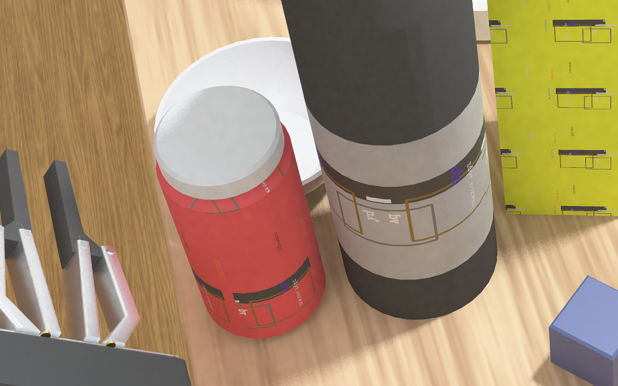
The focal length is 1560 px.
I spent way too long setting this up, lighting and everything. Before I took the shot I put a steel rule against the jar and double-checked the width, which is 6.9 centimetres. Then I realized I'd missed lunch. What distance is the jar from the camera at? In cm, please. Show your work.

Real span ≈ 6.9 cm (as stated)
Edges: (176, 228), (304, 195)
Apparent span = √((304 - 176)² + (228 - 195)²) = 132 px
Depth = focal length × real span / apparent span = 1560 × 6.9 / 132 = 81.5 cm
